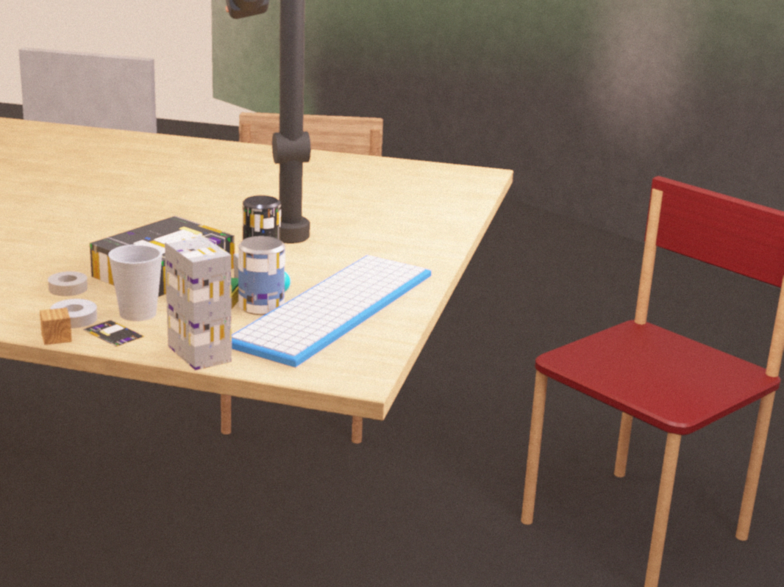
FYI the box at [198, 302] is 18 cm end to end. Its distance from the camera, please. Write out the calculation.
Physical span ≈ 18.0 cm, as given
Edge pixels: (197, 236), (201, 369)
Apparent span = √((201 − 197)² + (369 − 236)²) = 133 px
Focal length ≈ 1190 px
Depth = focal length × physical span ÷ apparent span = 1190 × 18.0 ÷ 133 = 161.1 cm
